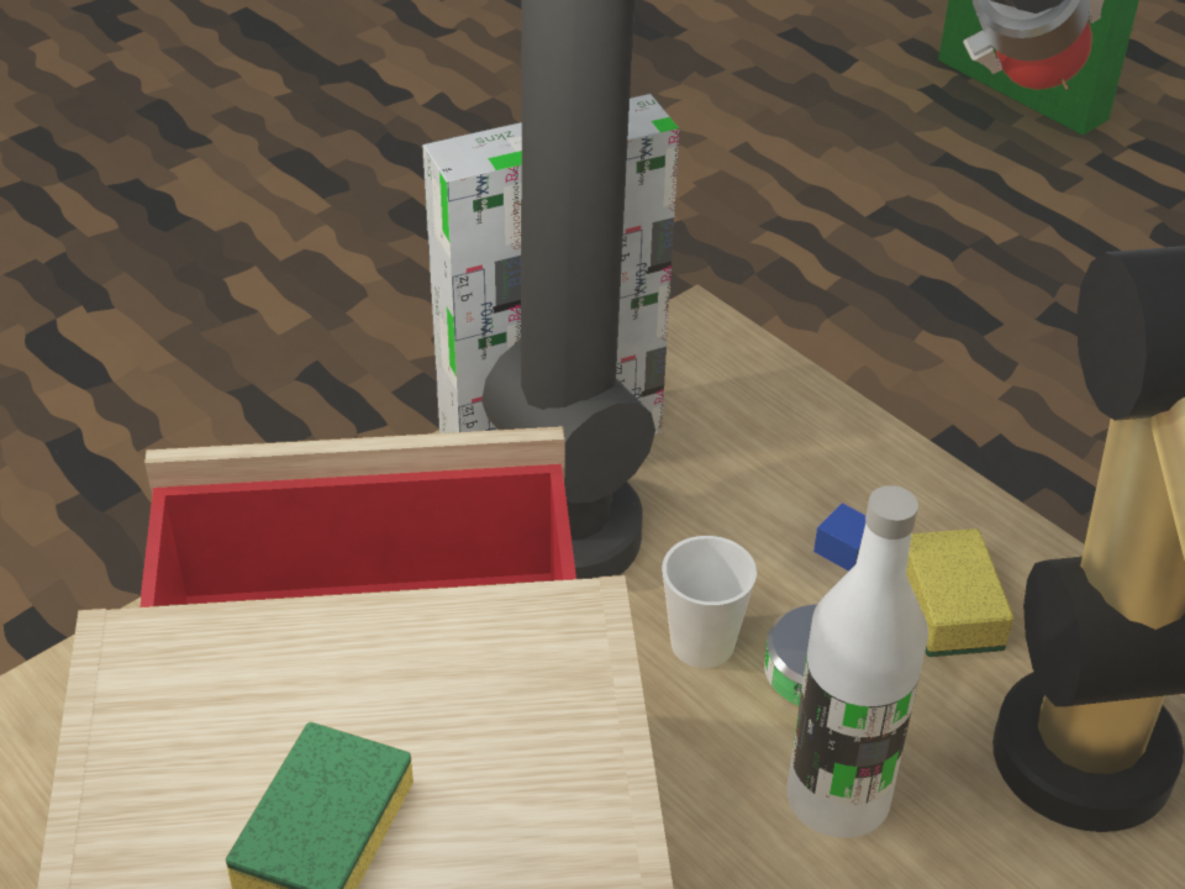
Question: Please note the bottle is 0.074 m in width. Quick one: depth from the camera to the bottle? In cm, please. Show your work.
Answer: True size = 7.4 cm, as given
Edges: (807, 650), (920, 672)
Size in the image = √((920 − 807)² + (672 − 650)²) = 115 px
Focal length ≈ 1760 px
Depth = focal length × true size / size in the image = 1760 × 7.4 / 115 = 113.3 cm
